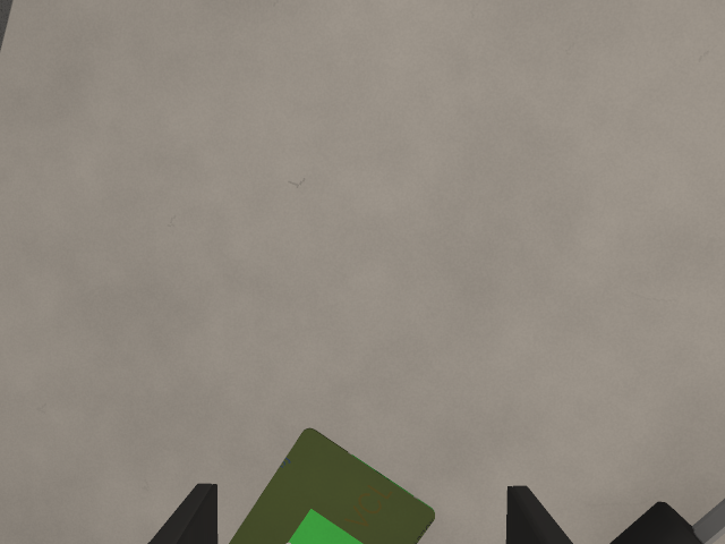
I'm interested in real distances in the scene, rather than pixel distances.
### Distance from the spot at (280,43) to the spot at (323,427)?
12.9 cm

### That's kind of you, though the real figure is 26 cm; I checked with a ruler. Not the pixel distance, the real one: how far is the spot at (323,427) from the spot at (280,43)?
26 cm

